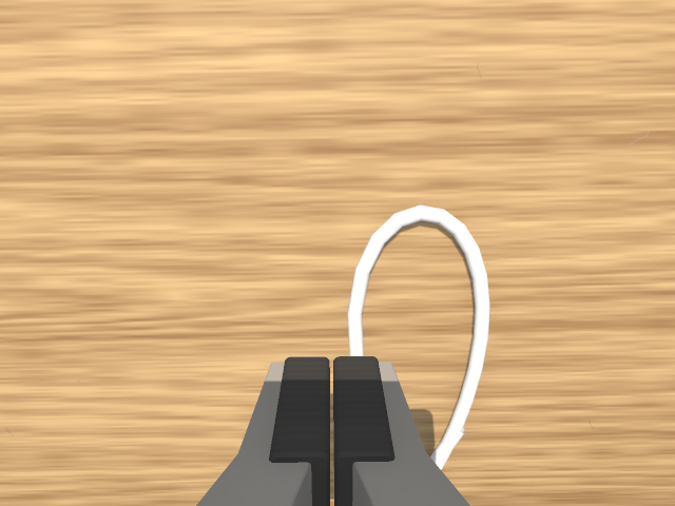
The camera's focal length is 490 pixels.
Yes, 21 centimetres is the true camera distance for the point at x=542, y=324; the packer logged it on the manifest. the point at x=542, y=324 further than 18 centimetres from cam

yes

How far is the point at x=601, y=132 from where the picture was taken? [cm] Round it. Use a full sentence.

Relative to the camera, the point at x=601, y=132 sits at a depth of 19 centimetres.

